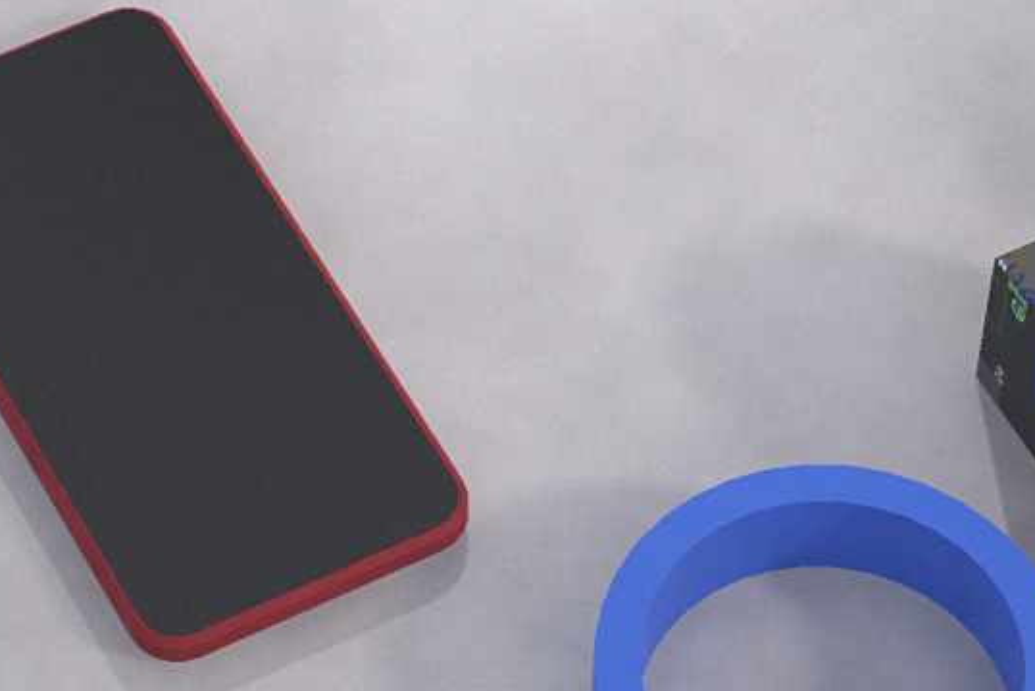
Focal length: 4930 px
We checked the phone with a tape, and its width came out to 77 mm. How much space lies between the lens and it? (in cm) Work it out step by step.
True span = 7.7 cm (given)
Endpoints: (4, 417), (306, 240)
Span in pixels = √((306 − 4)² + (417 − 240)²) = 350 px
Depth = focal length × true span ÷ span in pixels = 4930 × 7.7 ÷ 350 = 108.5 cm
